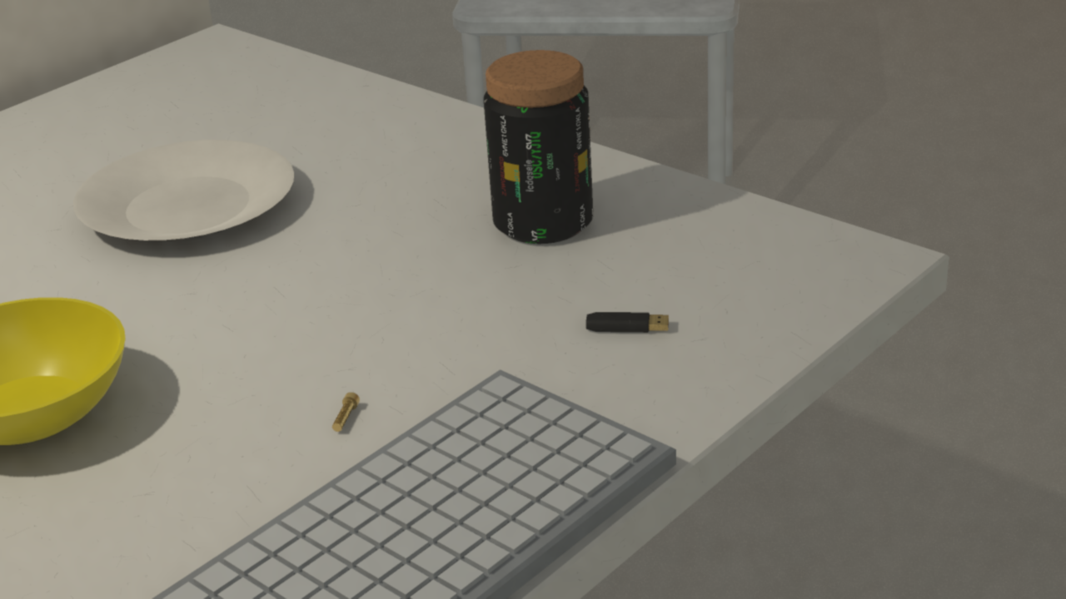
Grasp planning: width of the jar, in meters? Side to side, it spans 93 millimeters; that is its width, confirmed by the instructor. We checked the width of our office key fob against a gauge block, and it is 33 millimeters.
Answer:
I'll go with the given 0.093 m.
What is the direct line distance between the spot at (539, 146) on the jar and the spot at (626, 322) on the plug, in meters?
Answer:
0.193 m
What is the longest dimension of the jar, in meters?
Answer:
It's 0.177 m long.
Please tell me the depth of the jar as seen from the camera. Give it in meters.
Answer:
That's 1.438 m.
